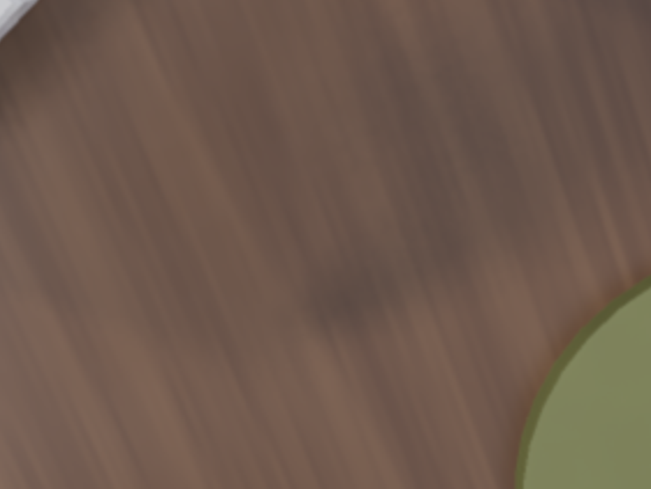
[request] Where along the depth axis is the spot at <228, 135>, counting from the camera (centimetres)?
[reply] Approx. 19.2 cm
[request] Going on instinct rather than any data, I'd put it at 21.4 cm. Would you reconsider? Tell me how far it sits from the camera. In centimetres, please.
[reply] Approx. 19.2 cm
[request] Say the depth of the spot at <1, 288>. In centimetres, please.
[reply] Approx. 18.9 cm
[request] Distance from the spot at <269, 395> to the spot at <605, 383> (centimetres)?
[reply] Approx. 7.3 cm
